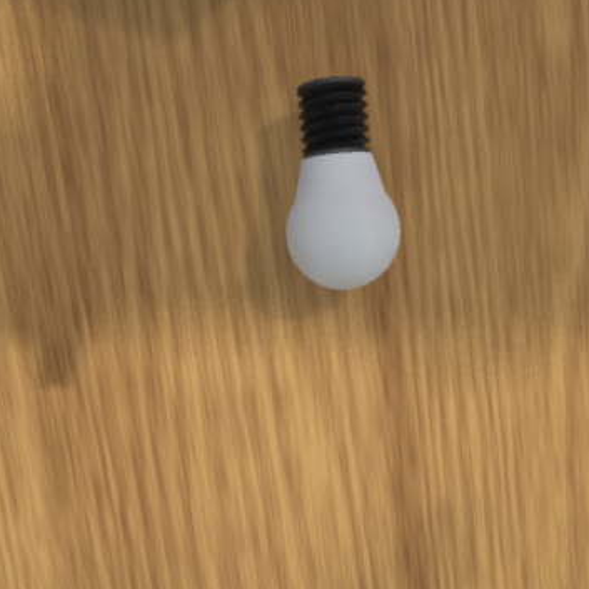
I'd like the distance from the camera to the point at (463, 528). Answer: 140 mm
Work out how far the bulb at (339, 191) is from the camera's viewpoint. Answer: 119 mm
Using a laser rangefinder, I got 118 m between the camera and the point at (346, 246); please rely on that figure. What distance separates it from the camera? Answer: 118 m can't be right. It looks like about 118 mm.
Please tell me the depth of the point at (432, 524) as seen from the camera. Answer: 140 mm
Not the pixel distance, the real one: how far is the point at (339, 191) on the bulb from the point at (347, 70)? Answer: 28 mm
